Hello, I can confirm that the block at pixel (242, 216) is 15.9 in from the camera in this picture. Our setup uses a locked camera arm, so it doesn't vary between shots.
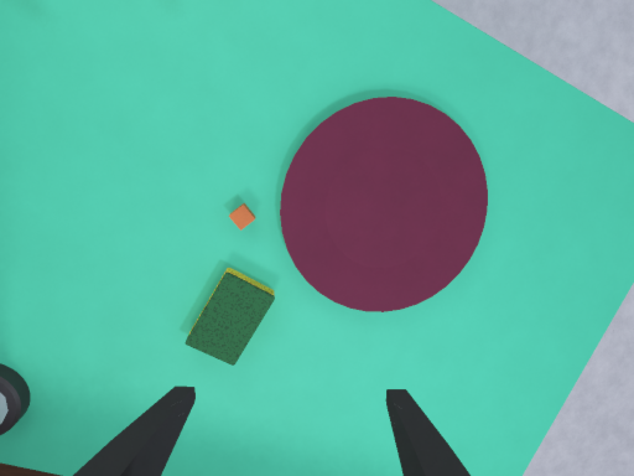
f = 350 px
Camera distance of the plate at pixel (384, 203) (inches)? 17.5 in.
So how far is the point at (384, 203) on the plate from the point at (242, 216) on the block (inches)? 6.9 in.
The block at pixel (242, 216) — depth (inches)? 15.9 in.
